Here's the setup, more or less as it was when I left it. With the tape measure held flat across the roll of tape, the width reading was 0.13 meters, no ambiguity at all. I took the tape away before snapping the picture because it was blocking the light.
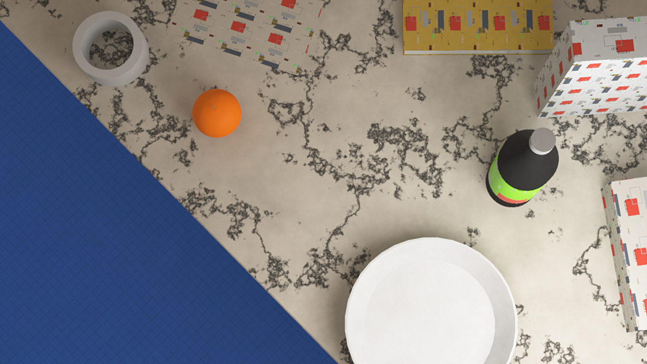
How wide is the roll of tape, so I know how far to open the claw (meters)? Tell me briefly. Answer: 0.13 meters
